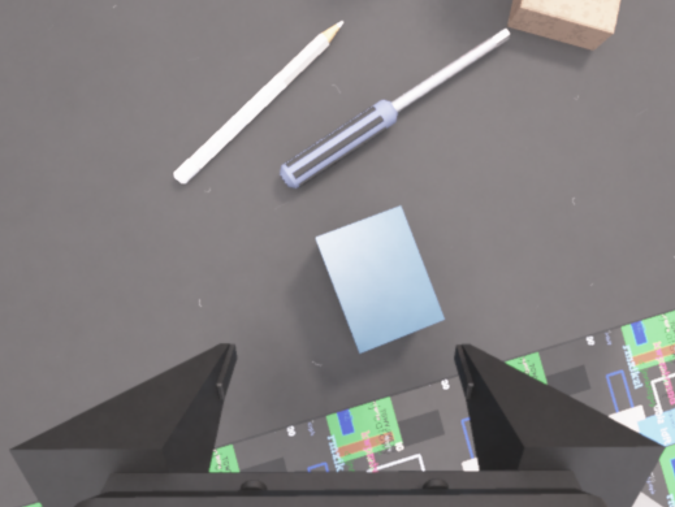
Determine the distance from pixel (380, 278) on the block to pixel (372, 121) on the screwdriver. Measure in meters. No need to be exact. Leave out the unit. 0.09
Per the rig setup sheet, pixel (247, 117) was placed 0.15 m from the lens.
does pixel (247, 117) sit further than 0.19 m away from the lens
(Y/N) N
